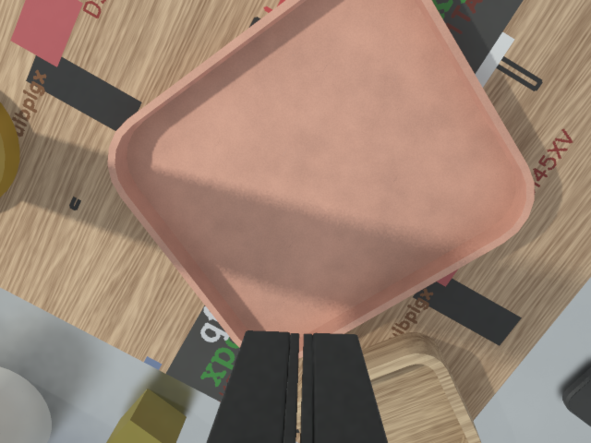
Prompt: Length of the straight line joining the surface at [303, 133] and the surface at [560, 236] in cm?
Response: Around 17.7 centimetres

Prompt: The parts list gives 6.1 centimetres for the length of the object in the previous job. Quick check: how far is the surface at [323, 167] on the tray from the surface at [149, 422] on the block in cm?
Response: Around 21.4 centimetres

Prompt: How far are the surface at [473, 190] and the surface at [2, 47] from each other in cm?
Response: Around 30.5 centimetres

